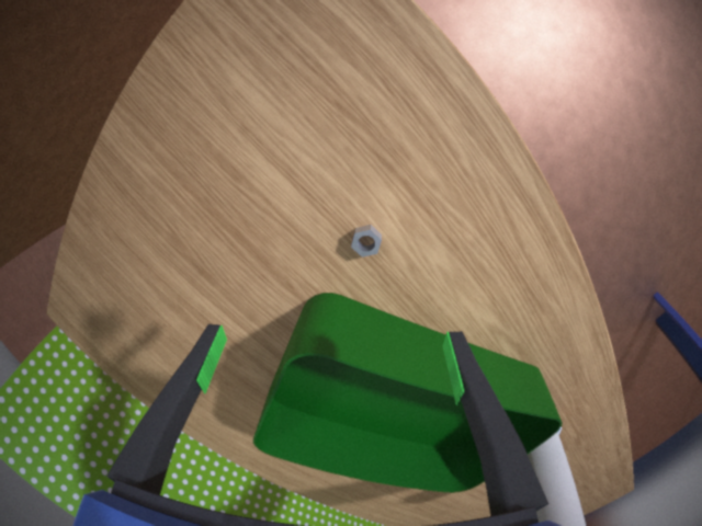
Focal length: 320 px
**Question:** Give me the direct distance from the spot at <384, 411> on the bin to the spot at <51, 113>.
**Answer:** ~52.4 cm

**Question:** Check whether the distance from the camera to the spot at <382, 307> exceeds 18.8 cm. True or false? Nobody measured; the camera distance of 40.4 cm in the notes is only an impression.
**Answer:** true

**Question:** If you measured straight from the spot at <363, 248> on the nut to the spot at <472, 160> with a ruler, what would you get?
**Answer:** Approximately 9.9 cm.

